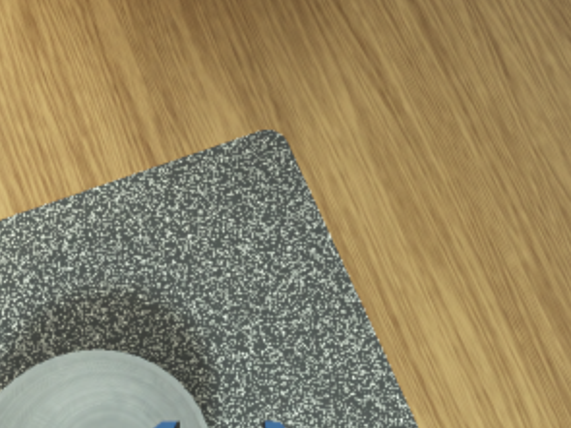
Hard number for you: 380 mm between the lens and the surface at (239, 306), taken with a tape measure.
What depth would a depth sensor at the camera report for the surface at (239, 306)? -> 380 mm.
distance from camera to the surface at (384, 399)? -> 372 mm.
